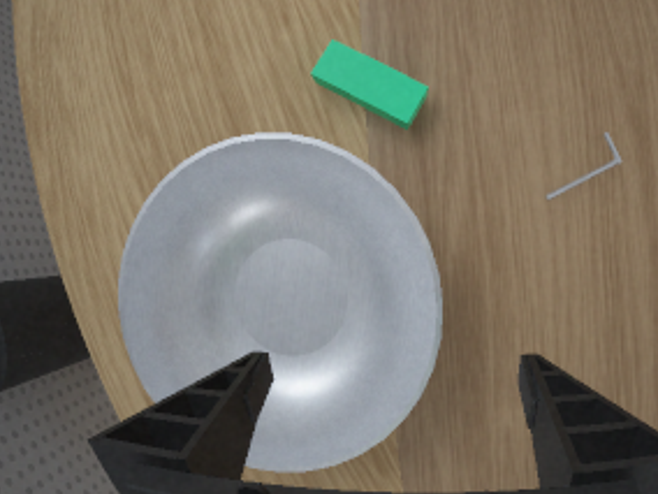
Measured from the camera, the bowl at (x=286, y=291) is 11 in away.
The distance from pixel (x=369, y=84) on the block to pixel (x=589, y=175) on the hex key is 6 in.
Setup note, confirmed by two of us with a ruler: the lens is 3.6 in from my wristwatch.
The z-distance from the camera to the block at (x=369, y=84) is 10 in.
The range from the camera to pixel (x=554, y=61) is 10 in.
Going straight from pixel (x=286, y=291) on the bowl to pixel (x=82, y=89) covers 9 in.
